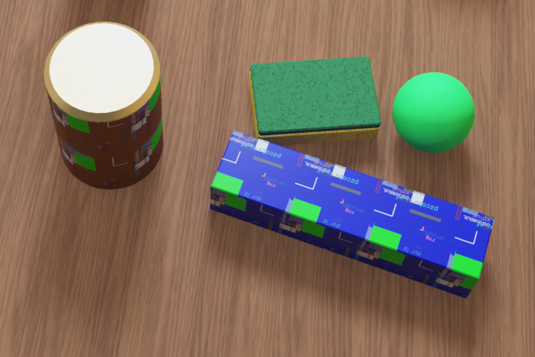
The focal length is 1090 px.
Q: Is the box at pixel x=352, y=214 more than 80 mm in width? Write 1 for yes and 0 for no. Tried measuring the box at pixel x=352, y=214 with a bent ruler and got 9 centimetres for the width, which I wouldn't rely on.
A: 0
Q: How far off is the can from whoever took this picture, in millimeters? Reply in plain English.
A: I'd estimate 676 mm.
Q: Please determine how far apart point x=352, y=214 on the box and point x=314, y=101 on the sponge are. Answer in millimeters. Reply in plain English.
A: ~96 mm
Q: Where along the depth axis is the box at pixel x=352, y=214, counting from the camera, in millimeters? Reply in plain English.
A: Maybe 717 mm.
